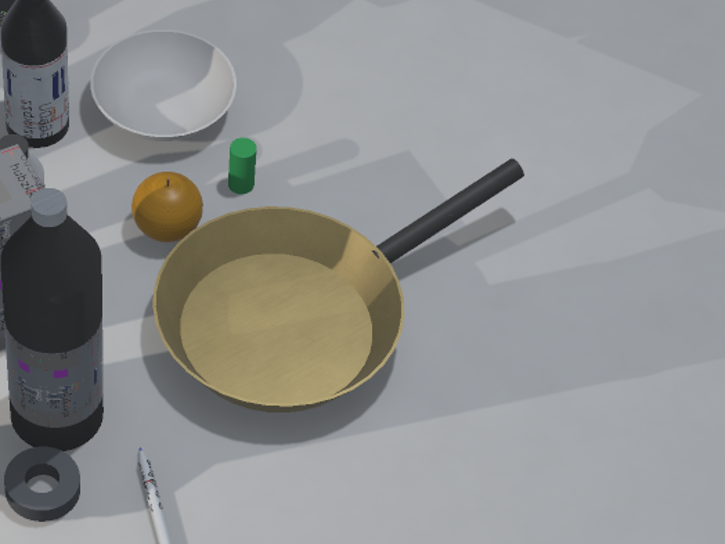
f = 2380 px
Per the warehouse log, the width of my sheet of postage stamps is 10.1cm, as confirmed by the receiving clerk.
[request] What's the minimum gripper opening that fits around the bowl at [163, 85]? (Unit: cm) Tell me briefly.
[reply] The true width of the bowl at [163, 85] is 15 cm.
